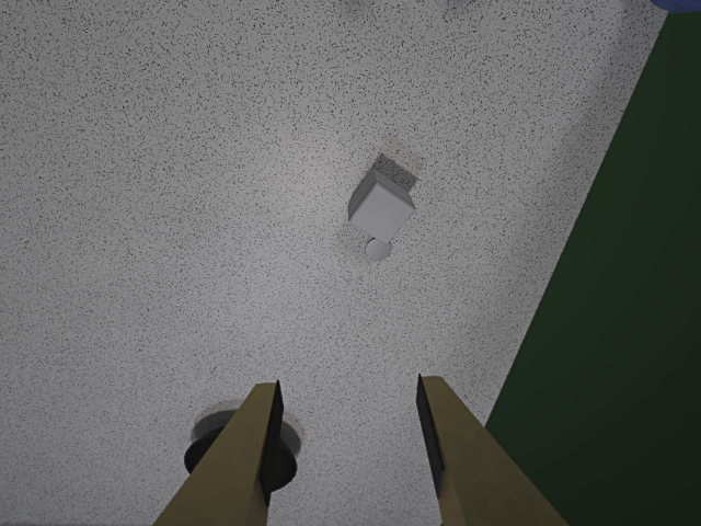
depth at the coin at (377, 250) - 328 millimeters
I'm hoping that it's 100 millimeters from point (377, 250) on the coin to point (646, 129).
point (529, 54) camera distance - 252 millimeters
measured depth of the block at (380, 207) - 270 millimeters
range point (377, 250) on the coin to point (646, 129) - 992 millimeters
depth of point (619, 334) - 1284 millimeters
